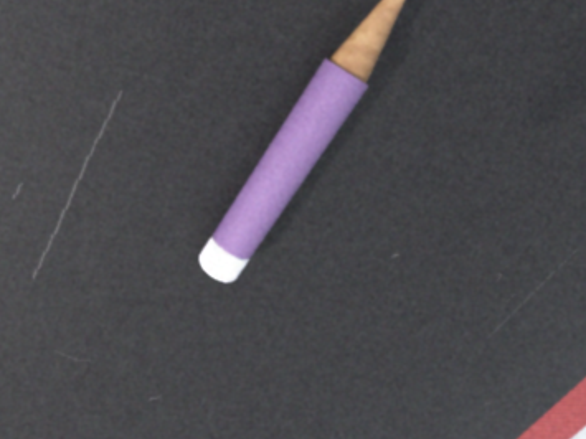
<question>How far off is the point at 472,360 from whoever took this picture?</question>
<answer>Approximately 33.5cm.</answer>
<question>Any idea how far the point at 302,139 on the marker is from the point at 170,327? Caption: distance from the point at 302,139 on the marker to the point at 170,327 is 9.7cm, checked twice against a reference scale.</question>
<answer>9.7cm.</answer>
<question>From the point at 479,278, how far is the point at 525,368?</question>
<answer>Approximately 14.2cm.</answer>
